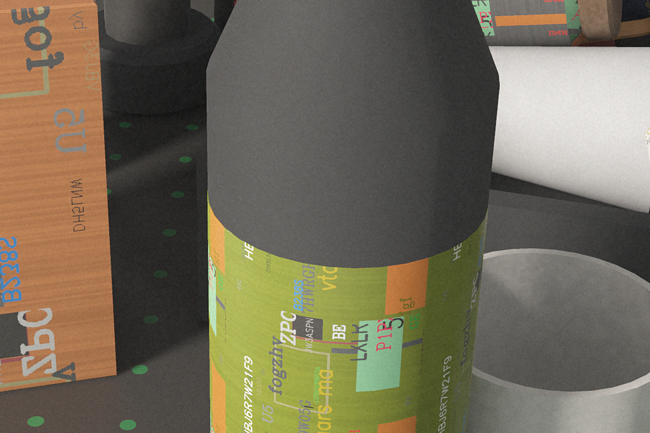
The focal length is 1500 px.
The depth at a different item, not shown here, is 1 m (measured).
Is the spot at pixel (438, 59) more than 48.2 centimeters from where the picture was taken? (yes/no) No
